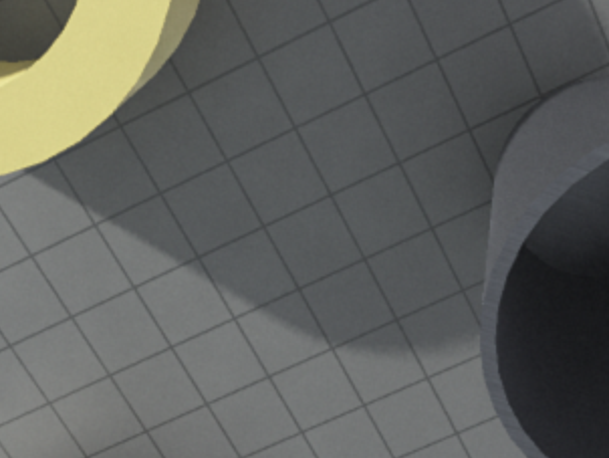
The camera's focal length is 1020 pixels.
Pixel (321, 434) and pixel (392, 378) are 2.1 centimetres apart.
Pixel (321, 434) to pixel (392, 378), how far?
2.1 centimetres
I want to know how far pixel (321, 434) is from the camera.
about 22.5 centimetres
